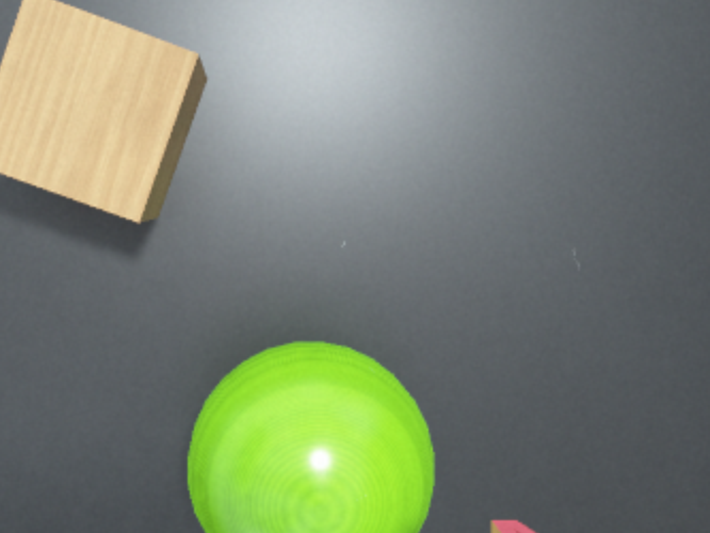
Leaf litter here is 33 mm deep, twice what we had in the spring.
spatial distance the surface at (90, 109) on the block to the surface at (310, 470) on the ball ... 103 mm
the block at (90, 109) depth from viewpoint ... 199 mm
